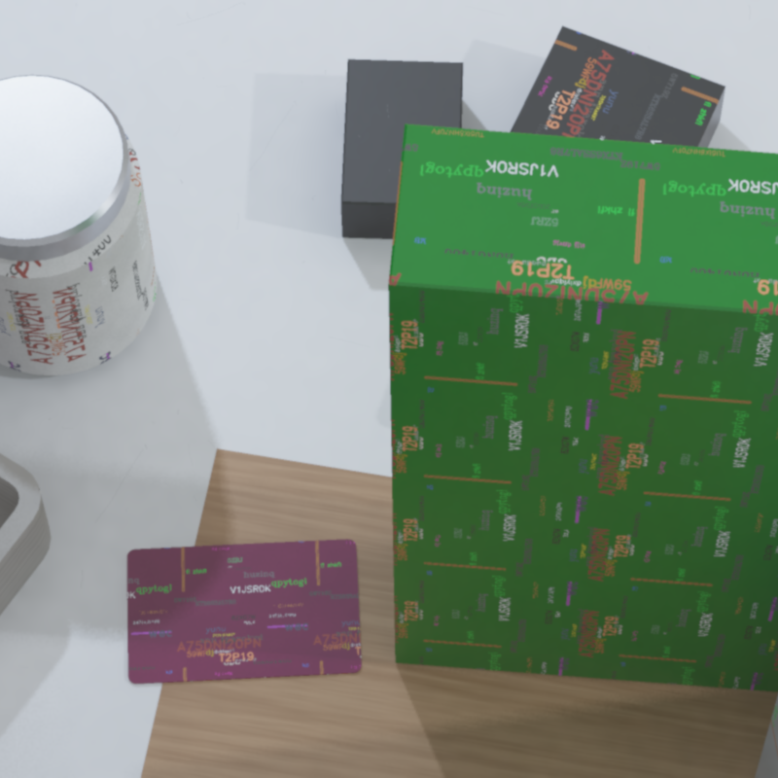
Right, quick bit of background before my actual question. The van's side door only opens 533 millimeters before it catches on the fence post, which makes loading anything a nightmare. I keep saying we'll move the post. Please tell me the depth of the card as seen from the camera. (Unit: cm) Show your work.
True span ≈ 8.5 cm
Endpoints: (128, 617), (358, 606)
Span in pixels = √((358 - 128)² + (617 - 606)²) = 230 px
Focal length ≈ 3180 px
Distance from the camera = focal length · true span / span in pixels = 3180 · 8.5 / 230 = 117.5 cm
